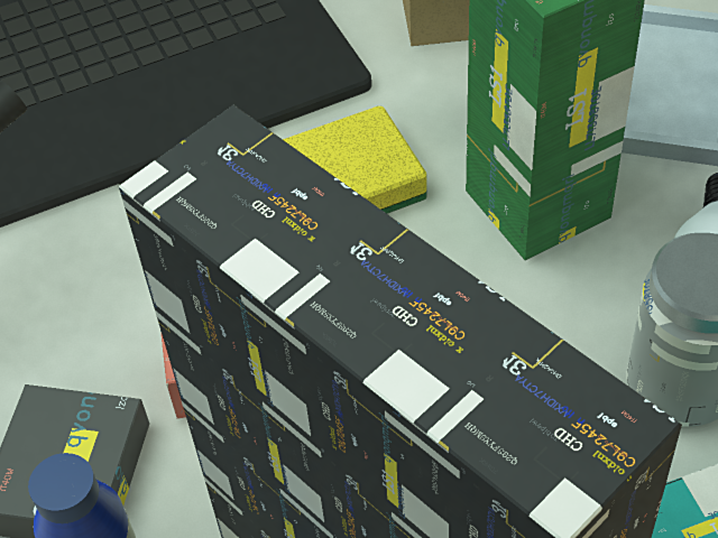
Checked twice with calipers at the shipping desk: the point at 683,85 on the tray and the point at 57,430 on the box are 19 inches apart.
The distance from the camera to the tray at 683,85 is 36 inches.
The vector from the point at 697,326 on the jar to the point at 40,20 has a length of 21.6 inches.
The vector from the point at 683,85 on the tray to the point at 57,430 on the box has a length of 19 inches.
